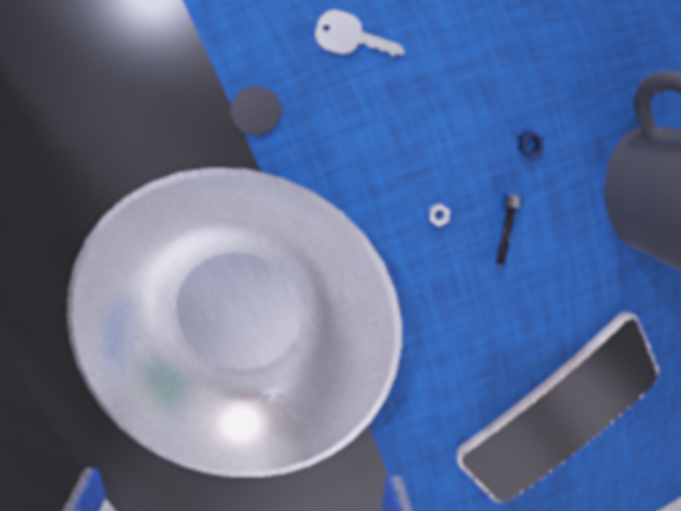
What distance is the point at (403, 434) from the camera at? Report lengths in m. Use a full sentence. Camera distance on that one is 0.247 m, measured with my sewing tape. Relative to the camera, the point at (403, 434) sits at a depth of 0.247 m.
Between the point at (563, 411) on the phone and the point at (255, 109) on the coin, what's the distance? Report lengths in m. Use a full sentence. Measured in 3D, the distance from the point at (563, 411) on the phone to the point at (255, 109) on the coin is 0.241 m.
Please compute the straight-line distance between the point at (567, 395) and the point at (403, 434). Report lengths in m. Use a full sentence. A straight line from the point at (567, 395) to the point at (403, 434) would be 0.103 m long.
